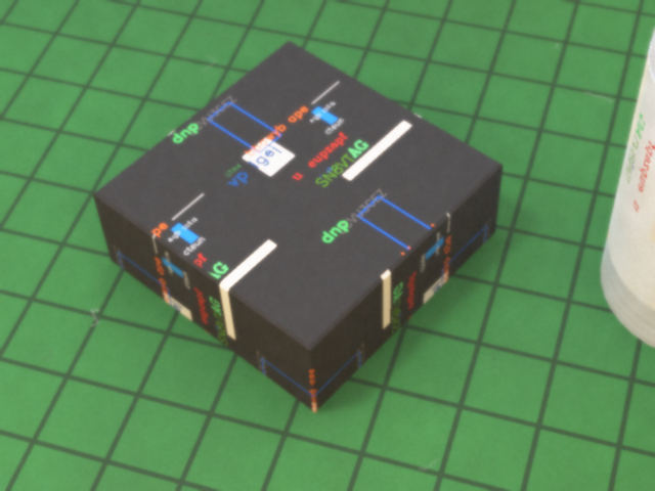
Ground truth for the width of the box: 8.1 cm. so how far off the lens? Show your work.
Actual span ~ 8.1 cm, as given
Edges: (185, 122), (425, 301)
Apparent span = sqrt((425 - 185)**2 + (301 - 122)**2) = 299 px
Focal length ~ 1250 px
Depth = focal length * actual span / apparent span = 1250 * 8.1 / 299 = 33.9 cm
